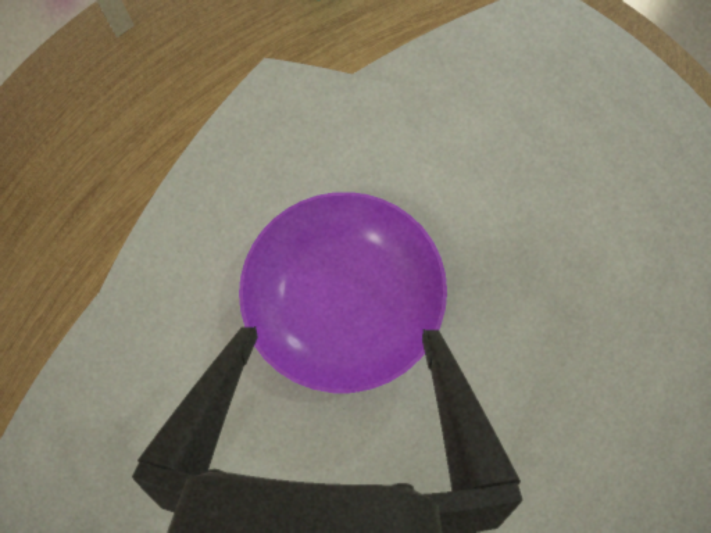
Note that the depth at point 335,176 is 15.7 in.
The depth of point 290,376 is 11.1 in.
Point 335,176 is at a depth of 15.7 in.
